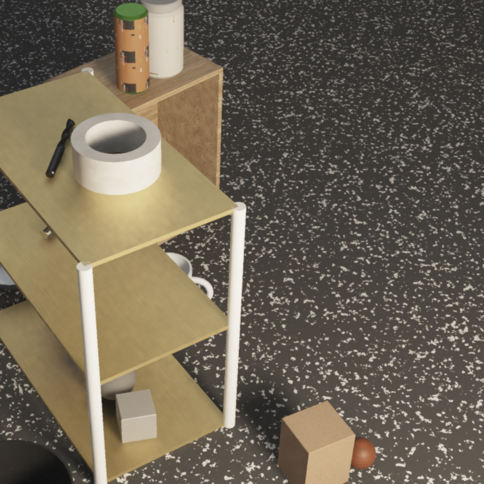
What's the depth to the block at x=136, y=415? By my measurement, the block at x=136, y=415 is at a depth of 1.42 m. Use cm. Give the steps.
Distance from the camera = 142.0 cm (your figure)
There's nothing to calculate: the depth is 142.0 cm.
